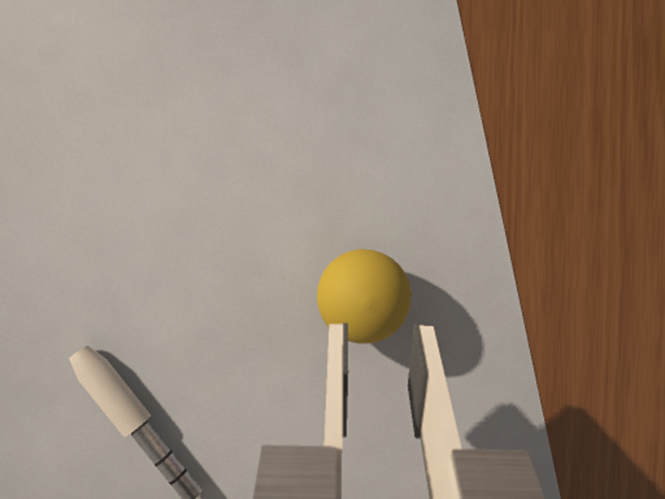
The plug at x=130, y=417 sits 16 centimetres from the camera.
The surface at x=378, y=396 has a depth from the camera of 17 centimetres.
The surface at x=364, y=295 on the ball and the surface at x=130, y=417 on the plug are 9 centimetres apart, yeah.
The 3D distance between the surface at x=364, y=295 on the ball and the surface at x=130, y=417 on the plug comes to 9 centimetres.
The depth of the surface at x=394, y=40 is 18 centimetres.
